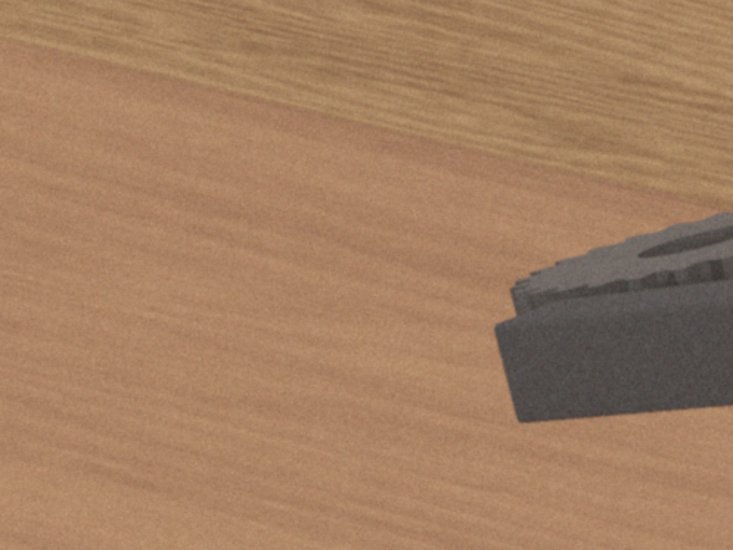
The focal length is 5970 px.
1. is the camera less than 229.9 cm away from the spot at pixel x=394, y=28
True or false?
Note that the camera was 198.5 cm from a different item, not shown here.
True.
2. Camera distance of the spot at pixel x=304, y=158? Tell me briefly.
The depth of the spot at pixel x=304, y=158 is 85.2 cm.
